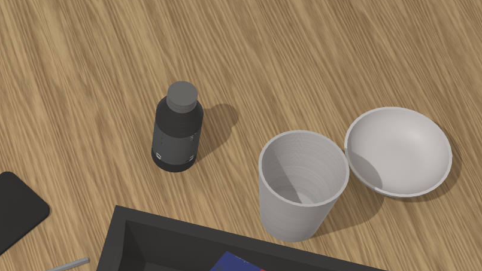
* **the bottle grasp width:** 0.05 metres.
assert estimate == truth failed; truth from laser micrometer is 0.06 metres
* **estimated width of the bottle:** 0.06 metres.
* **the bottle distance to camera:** 1.91 metres.
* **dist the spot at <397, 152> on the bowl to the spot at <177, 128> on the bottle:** 0.33 metres.
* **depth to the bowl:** 2.01 metres.
